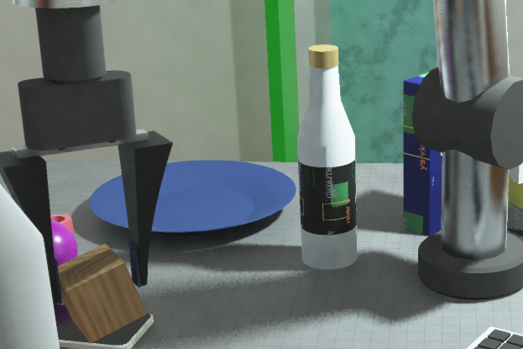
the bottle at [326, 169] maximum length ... 23.6 cm
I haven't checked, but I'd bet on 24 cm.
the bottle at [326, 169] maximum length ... 23.6 cm
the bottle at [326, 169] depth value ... 111.3 cm
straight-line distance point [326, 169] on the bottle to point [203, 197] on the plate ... 29 cm
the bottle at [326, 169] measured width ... 5.8 cm
